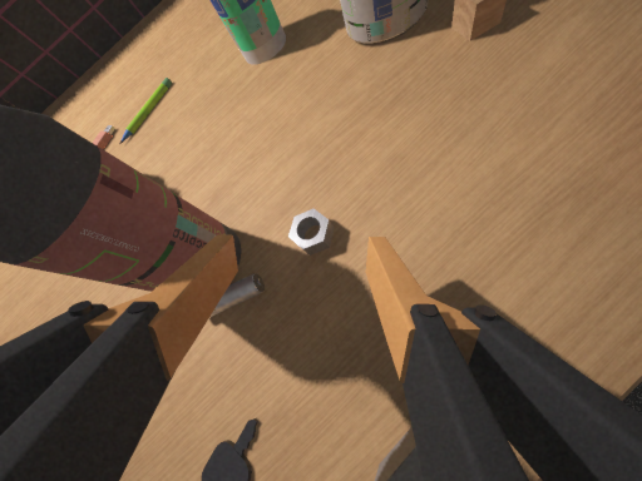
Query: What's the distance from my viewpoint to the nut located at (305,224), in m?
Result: 0.174
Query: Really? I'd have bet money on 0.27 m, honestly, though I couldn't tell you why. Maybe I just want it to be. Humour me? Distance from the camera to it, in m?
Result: 0.174
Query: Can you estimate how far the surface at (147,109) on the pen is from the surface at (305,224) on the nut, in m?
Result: 0.304
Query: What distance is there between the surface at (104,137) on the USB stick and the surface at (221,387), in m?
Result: 0.364
